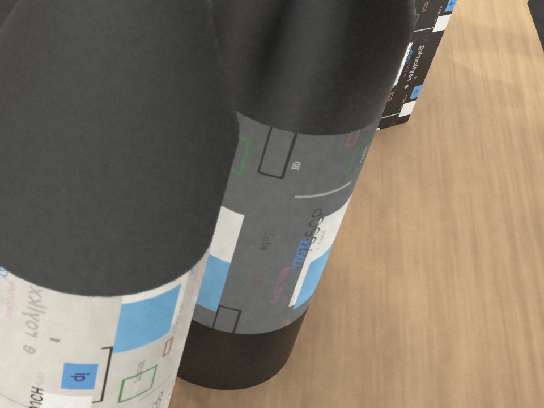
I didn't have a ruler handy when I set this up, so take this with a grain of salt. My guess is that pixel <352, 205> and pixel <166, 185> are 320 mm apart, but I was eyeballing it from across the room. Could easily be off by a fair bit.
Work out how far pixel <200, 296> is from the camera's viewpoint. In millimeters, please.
about 401 mm
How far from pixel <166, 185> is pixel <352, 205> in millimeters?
about 323 mm
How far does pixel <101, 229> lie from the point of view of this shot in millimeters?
about 245 mm
